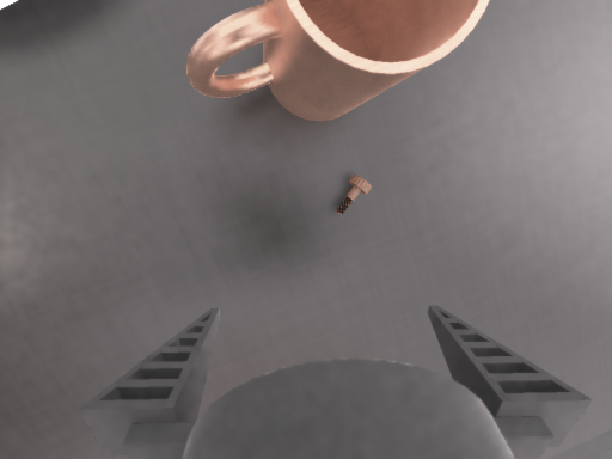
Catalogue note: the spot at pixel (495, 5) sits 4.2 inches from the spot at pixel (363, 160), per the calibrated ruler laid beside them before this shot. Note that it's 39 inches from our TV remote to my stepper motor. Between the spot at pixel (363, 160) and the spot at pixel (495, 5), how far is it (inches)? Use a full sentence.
Measured point to point, the spot at pixel (495, 5) and the spot at pixel (363, 160) are 4.2 inches apart.
